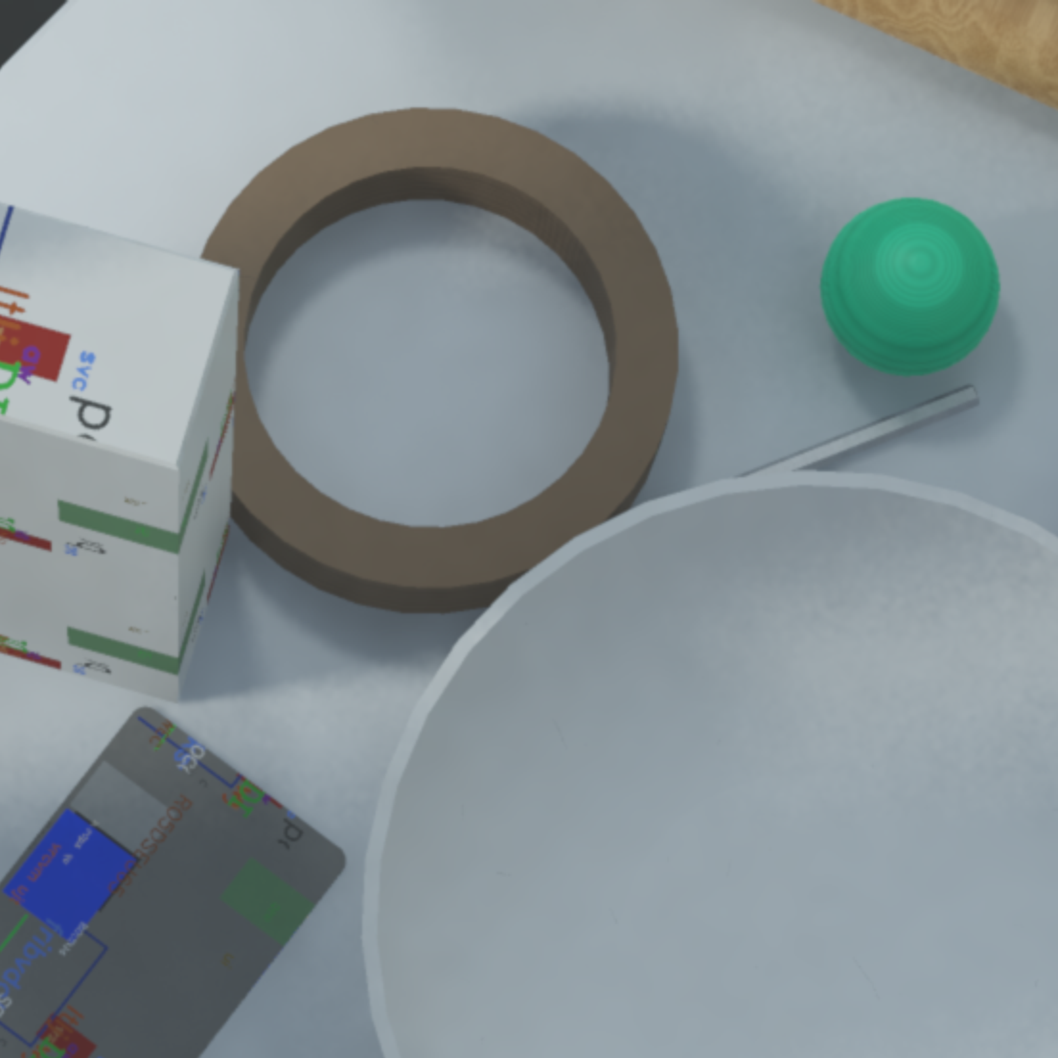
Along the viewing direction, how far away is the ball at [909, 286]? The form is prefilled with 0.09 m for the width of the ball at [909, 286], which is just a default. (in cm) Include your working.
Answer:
Physical size ≈ 3.6 cm
Edges: (821, 286), (999, 286)
Size in pixels = 999 - 821 = 178 px
Focal length ≈ 6340 px
Distance = focal length × physical size / size in pixels = 6340 × 3.6 / 178 = 128.2 cm
